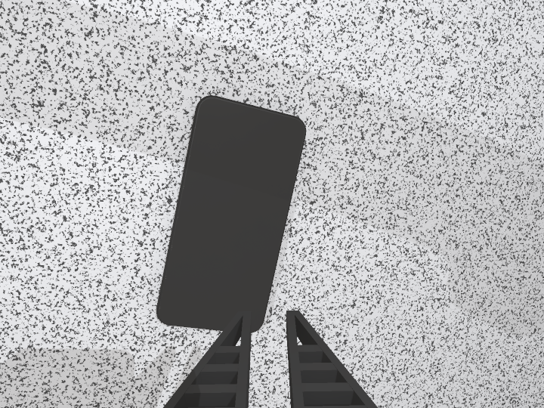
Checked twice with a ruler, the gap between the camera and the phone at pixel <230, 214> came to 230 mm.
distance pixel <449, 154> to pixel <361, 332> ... 132 mm.
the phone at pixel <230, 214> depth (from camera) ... 230 mm.
